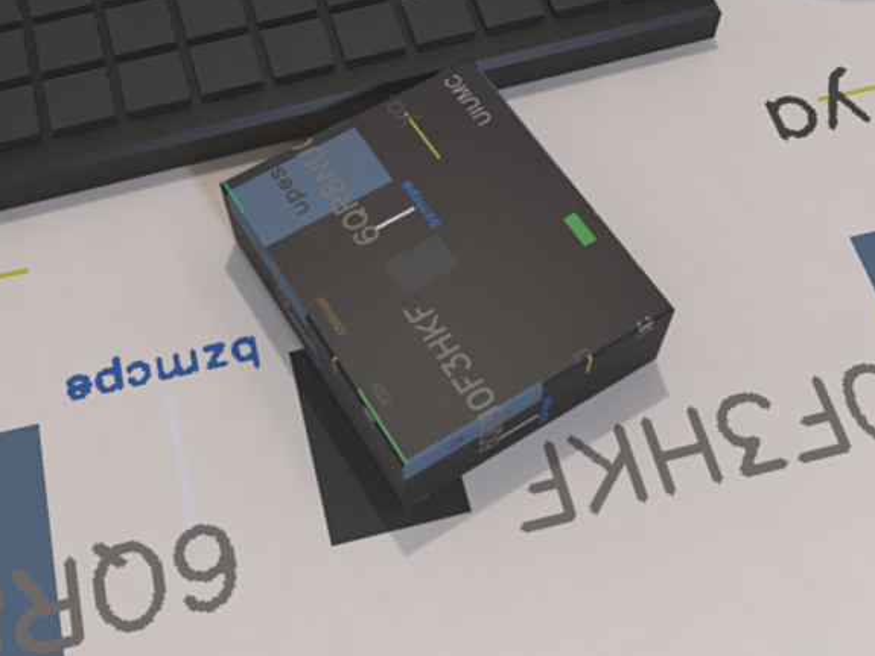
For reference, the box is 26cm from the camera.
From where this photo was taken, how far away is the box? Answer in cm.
26
